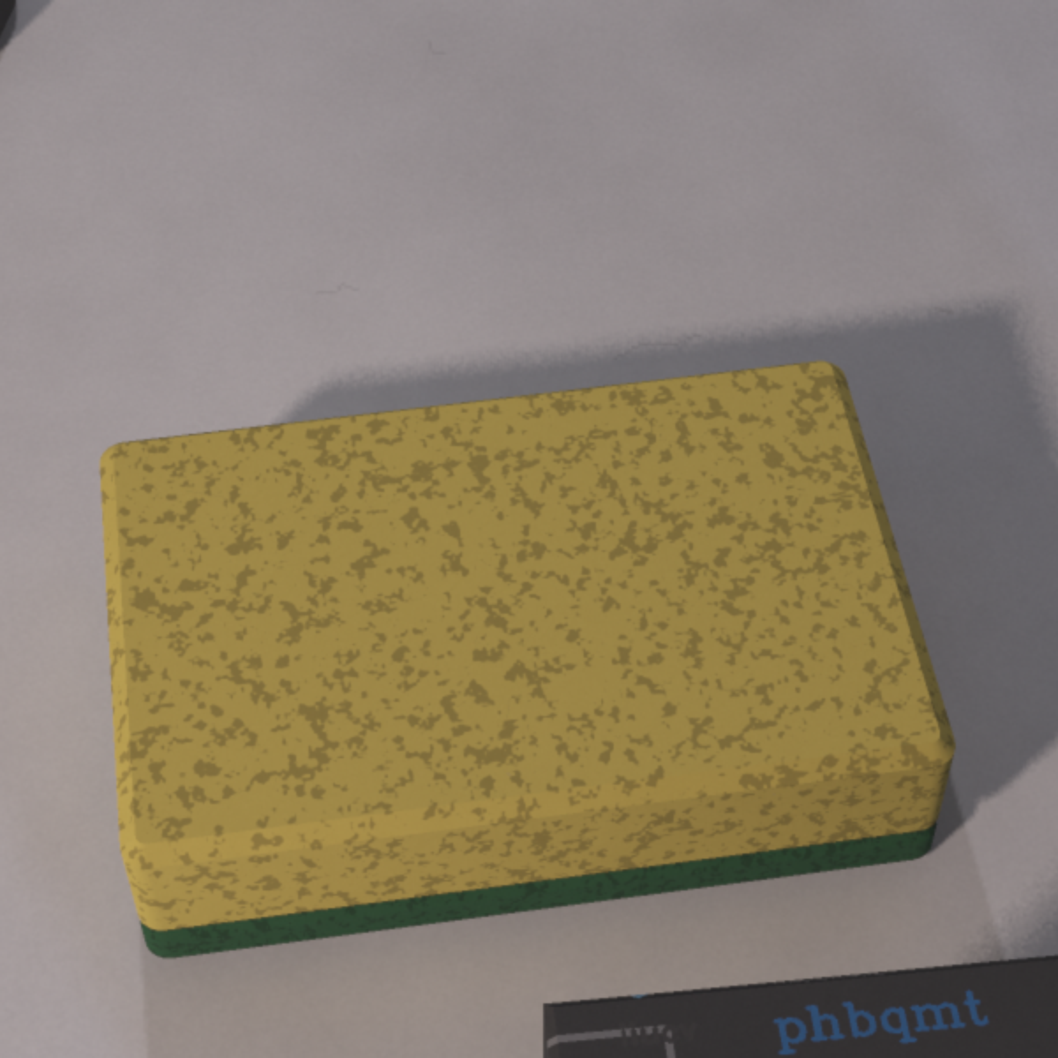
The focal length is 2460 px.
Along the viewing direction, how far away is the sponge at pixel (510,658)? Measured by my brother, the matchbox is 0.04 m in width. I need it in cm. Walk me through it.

Physical span ≈ 6.5 cm
Edge pixels: (485, 401), (552, 908)
Span in pixels = √((552 - 485)² + (908 - 401)²) = 511 px
Depth = focal length · physical span / span in pixels = 2460 · 6.5 / 511 = 31.3 cm
